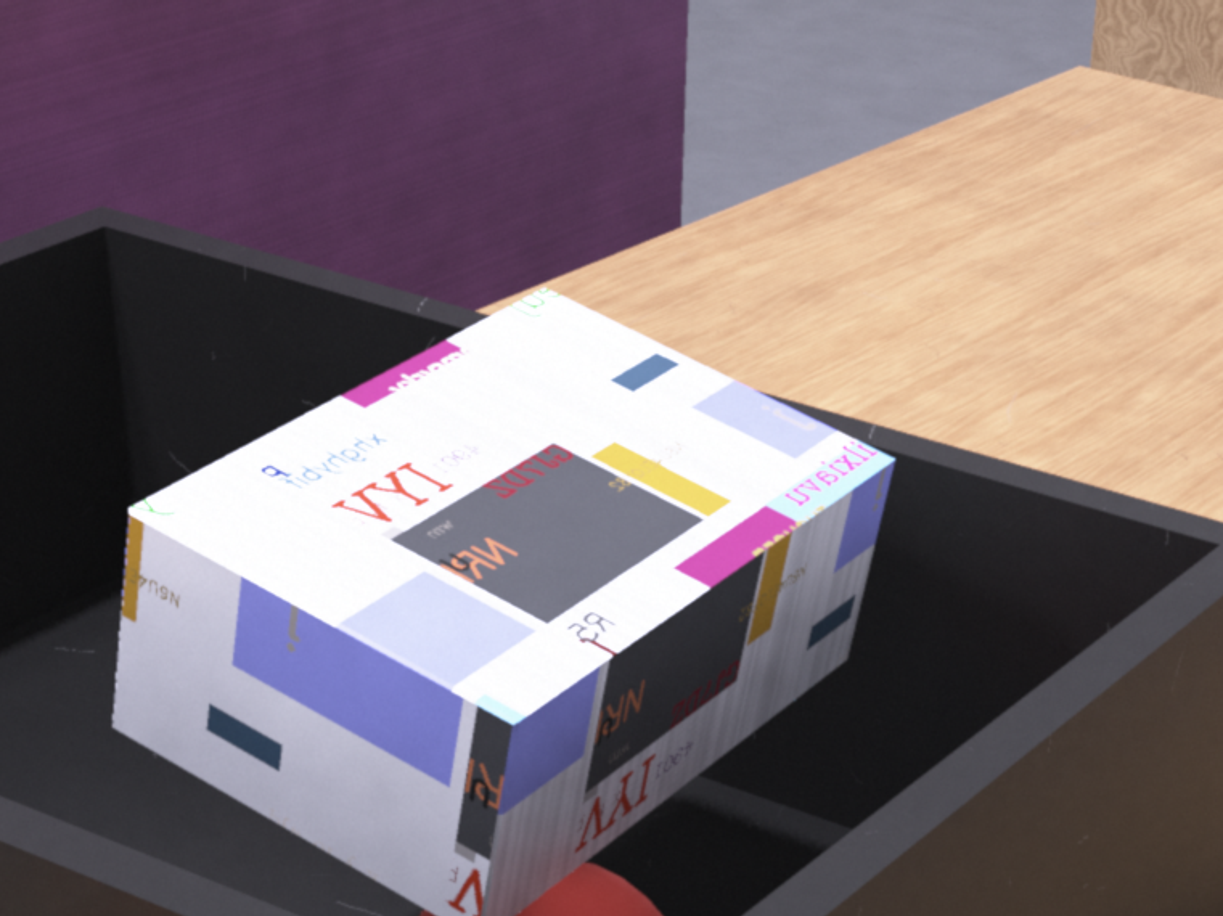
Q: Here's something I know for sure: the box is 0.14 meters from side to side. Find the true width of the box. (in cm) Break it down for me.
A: Actual size = 14.0 cm (as stated)
So the width is 14.0 cm.
